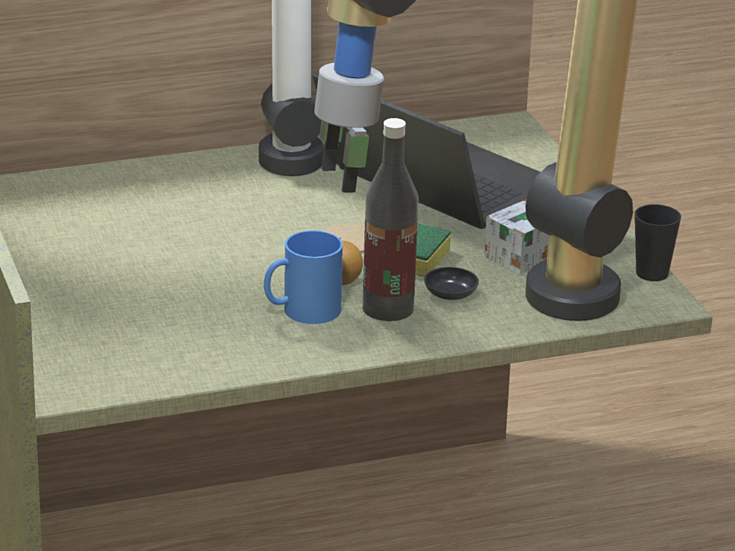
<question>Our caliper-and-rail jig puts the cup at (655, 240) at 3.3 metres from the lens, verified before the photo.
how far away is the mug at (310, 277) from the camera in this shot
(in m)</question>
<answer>3.2 metres</answer>
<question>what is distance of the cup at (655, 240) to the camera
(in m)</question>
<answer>3.3 metres</answer>
